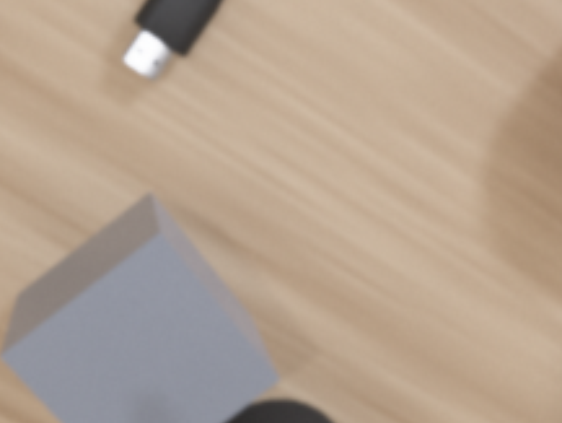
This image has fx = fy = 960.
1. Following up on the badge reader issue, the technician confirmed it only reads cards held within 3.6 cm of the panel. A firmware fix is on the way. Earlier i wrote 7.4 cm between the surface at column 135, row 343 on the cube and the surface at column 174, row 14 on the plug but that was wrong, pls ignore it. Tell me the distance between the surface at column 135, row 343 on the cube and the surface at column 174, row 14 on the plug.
They're about 6.3 cm apart.
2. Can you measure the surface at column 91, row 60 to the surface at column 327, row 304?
Just about 7.3 cm.
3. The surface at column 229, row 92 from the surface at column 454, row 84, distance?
~4.8 cm
